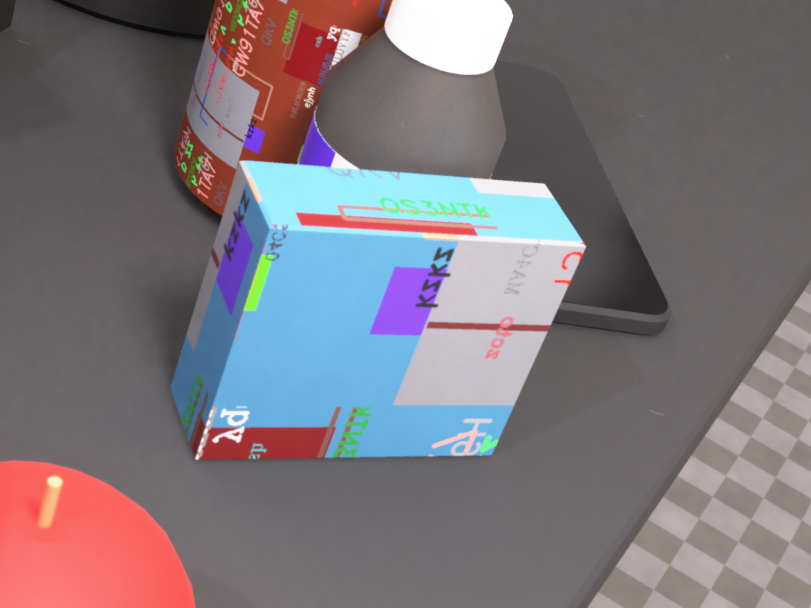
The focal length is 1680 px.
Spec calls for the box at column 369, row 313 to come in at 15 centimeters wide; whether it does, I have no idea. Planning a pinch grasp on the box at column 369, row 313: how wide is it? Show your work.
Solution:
Distance from the camera ≈ 42.1 cm
Edges: (195, 307), (545, 335)
Size in the image = √((545 − 195)² + (335 − 307)²) = 351 px
True size = distance from the camera × size in the image ÷ focal length = 42.1 × 351 ÷ 1680 = 8.8 cm
